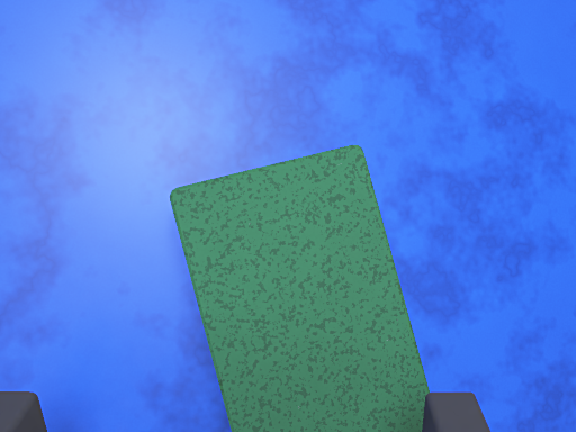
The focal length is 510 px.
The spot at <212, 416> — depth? 20.2 centimeters
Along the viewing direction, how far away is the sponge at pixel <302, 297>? 17.4 centimeters
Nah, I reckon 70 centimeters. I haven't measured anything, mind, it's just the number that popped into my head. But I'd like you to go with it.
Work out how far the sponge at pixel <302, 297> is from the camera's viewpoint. 17.4 centimeters
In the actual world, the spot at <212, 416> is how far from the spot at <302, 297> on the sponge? 6.8 centimeters
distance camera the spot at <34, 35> 19.9 centimeters
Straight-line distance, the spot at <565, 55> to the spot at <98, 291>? 23.6 centimeters
